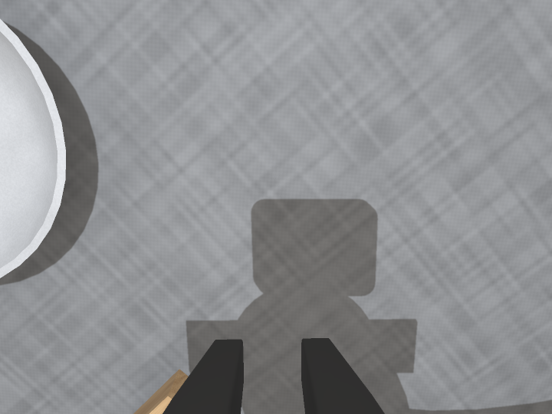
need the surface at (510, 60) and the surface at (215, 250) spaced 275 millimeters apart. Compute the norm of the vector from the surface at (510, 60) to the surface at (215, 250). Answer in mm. 137 millimeters.
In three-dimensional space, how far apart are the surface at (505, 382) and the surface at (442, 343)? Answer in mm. 36 millimeters.
